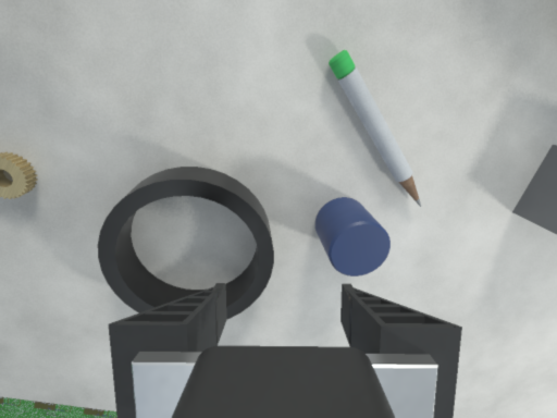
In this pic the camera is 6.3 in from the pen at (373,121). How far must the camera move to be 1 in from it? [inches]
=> 5.3
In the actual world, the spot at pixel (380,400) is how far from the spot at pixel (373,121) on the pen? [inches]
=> 5.2
